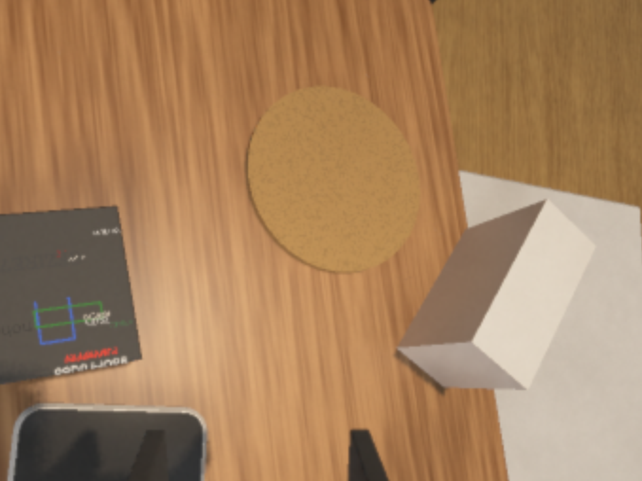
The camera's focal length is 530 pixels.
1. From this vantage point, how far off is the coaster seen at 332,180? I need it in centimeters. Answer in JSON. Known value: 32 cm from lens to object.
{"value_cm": 32}
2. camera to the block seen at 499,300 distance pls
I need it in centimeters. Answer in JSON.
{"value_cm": 27.7}
